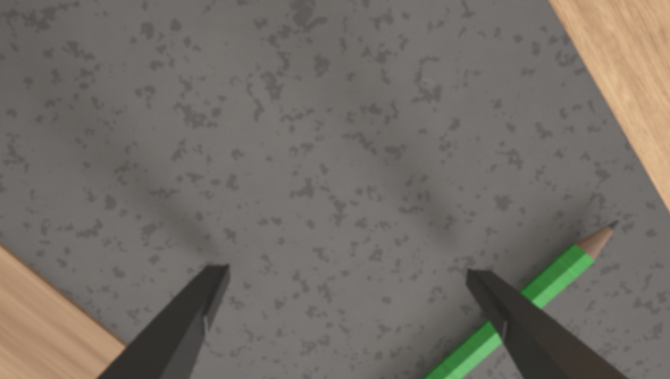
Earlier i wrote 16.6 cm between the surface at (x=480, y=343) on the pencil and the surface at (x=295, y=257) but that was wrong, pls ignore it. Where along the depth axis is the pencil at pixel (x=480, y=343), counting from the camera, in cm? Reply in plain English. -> The distance between the lens and the pencil at pixel (x=480, y=343) is 14 cm.
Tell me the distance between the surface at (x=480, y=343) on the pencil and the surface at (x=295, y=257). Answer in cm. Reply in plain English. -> As the crow flies, the surface at (x=480, y=343) on the pencil to the surface at (x=295, y=257) is 6.8 cm.
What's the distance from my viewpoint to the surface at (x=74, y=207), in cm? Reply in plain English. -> Along the camera's viewing axis, the surface at (x=74, y=207) is 12.5 cm out.
